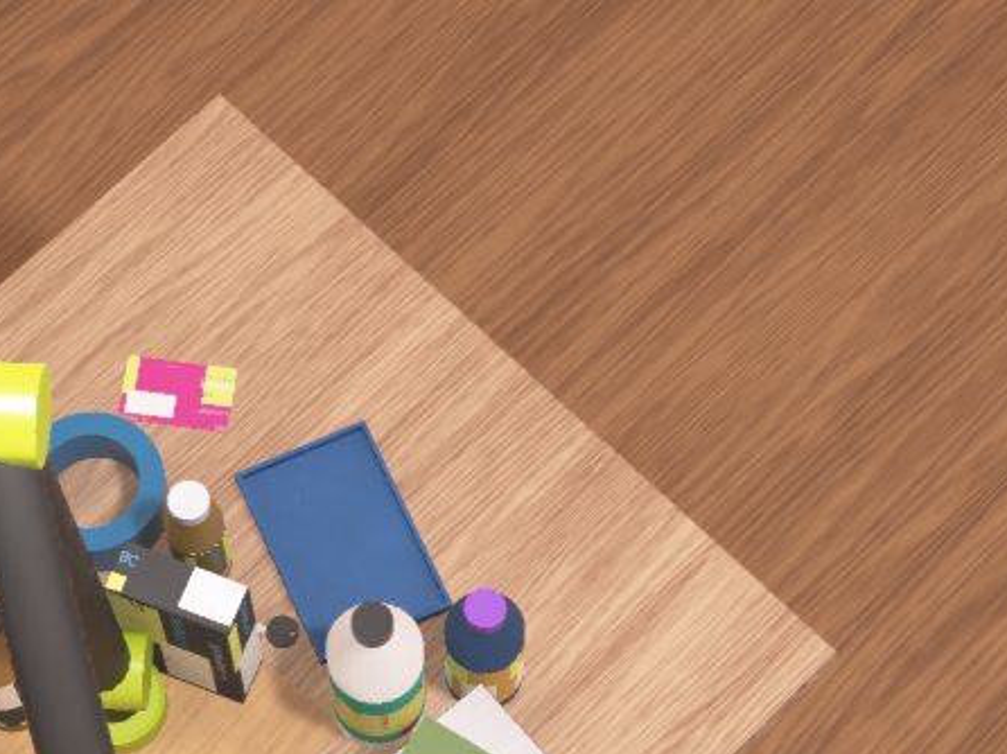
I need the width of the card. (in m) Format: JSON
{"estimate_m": 0.05}
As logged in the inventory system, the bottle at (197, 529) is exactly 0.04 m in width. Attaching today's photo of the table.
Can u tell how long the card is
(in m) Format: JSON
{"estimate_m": 0.08}
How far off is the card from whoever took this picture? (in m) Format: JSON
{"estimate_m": 2.32}
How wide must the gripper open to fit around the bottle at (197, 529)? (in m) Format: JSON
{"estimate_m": 0.04}
